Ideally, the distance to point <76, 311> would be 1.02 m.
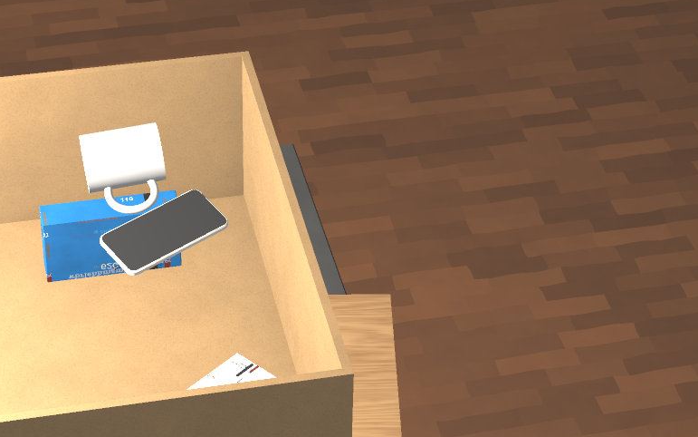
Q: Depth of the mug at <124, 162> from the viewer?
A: approx. 2.64 m
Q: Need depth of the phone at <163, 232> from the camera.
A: approx. 2.63 m
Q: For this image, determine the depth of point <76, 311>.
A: approx. 2.66 m
